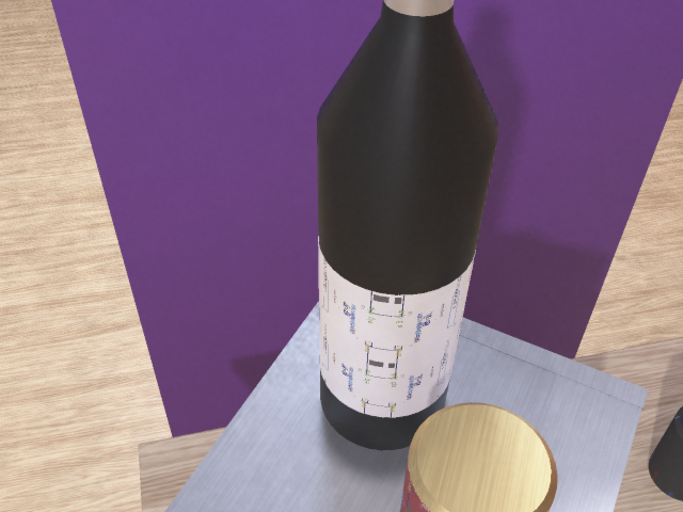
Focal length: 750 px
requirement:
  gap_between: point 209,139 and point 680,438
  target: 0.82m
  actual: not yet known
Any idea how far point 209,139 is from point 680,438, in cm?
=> 60.6 cm
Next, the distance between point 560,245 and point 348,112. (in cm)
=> 94.2 cm
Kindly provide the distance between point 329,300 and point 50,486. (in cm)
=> 132.7 cm
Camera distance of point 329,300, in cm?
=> 42.2 cm
